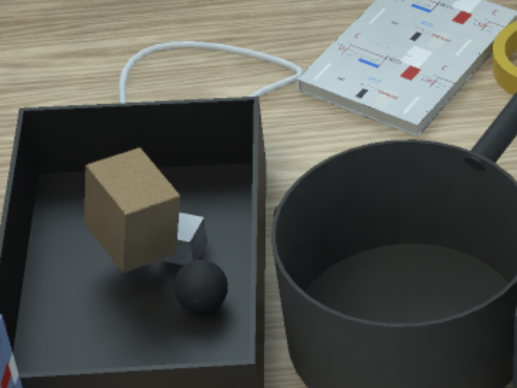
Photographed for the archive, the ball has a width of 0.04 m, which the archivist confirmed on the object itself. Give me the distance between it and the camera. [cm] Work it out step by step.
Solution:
Real size ≈ 4.0 cm (from the question)
Edges: (176, 274), (223, 298)
Apparent size = √((223 - 176)² + (298 - 274)²) = 53 px
Focal length ≈ 1760 px
Distance from the camera = focal length · real size / apparent size = 1760 · 4.0 / 53 = 132.8 cm
